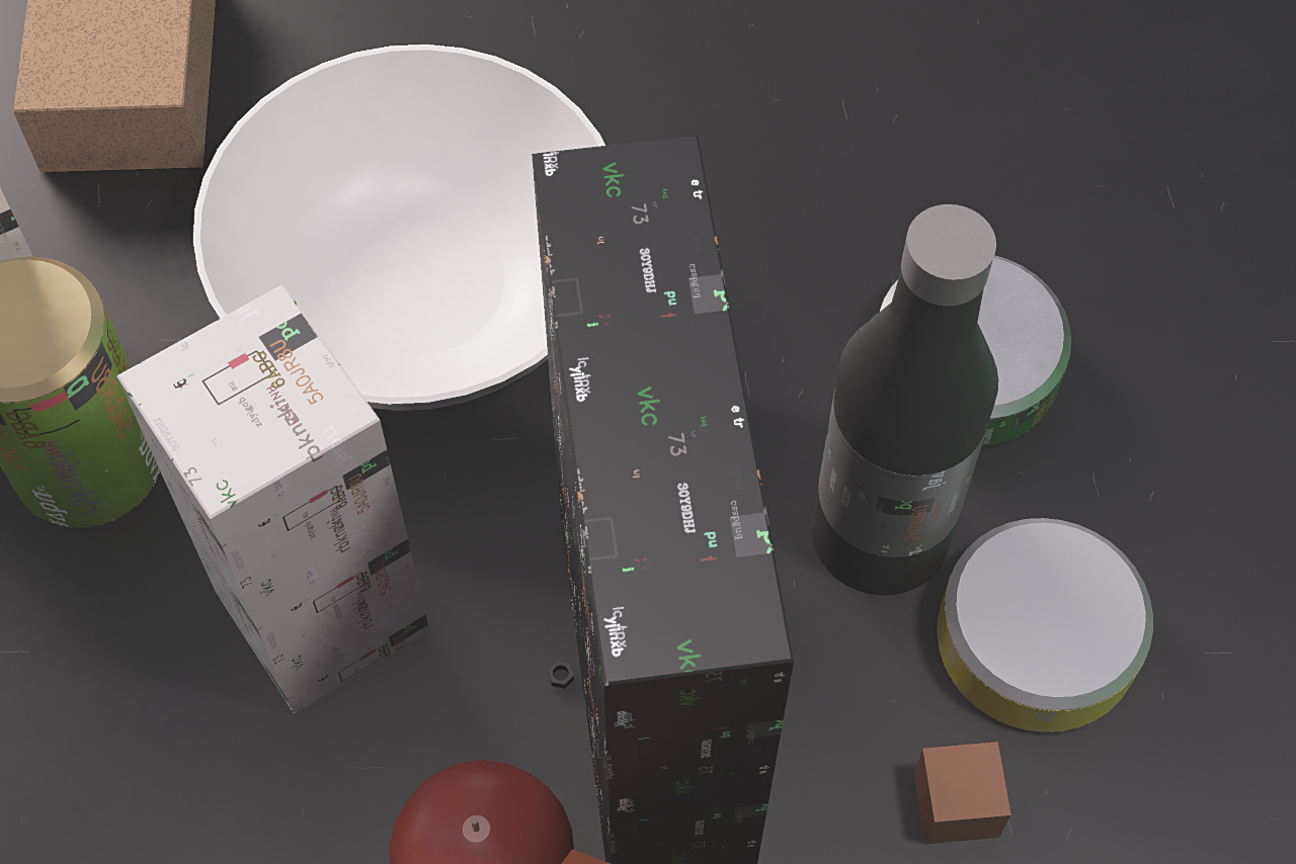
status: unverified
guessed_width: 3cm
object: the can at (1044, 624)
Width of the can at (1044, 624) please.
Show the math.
Depth ≈ 84.4 cm
Edge pixels: (950, 578), (1137, 672)
Size in pixels = √((1137 − 950)² + (672 − 578)²) = 209 px
Focal length ≈ 2080 px
Real size = depth × size in pixels ÷ focal length = 84.4 × 209 ÷ 2080 = 8.5 cm
